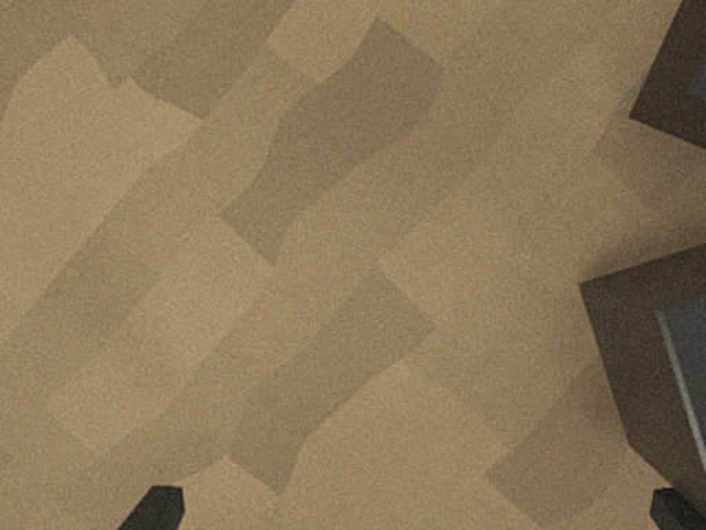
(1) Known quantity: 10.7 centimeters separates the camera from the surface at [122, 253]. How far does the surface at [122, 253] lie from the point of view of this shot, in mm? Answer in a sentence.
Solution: The camera is 107 mm from the surface at [122, 253].
